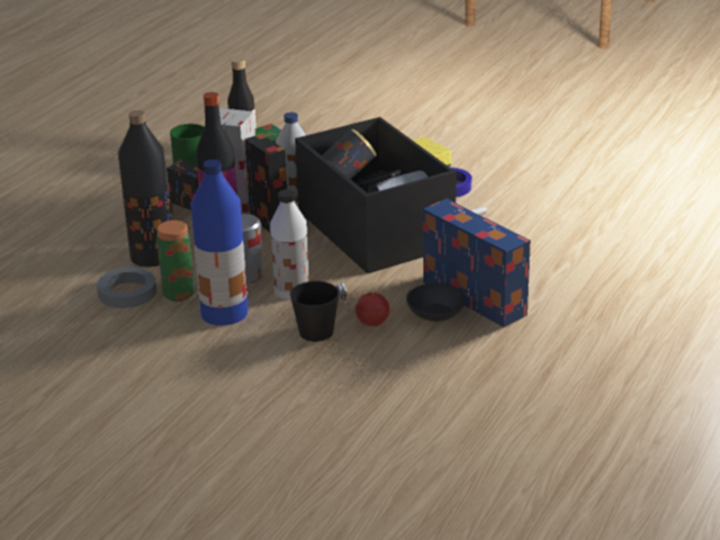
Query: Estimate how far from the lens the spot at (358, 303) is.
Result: 2.66 m
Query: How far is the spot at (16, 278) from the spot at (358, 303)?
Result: 0.7 m
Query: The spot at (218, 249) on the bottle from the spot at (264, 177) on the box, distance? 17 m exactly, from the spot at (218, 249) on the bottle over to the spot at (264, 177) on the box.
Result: Roughly 0.36 m. The 17 m figure must have the wrong number or unit.
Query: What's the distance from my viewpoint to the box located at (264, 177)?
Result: 2.93 m
